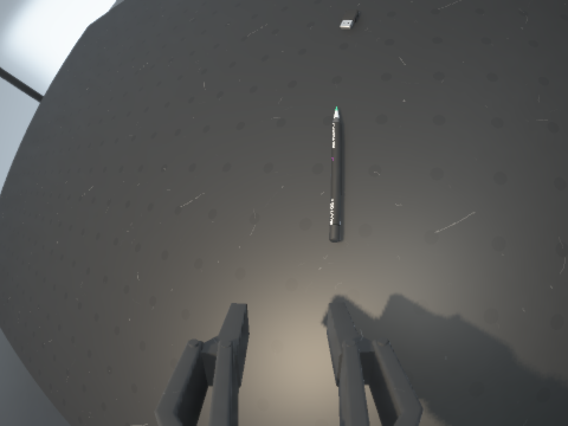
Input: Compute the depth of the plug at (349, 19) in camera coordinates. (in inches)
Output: It's 12.7 inches away.
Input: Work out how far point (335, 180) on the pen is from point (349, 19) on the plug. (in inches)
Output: About 8.2 inches.
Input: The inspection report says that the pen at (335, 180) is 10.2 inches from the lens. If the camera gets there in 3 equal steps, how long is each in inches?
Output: That would be 3.4 inches.
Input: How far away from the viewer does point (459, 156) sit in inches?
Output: The depth is 8.9 inches.
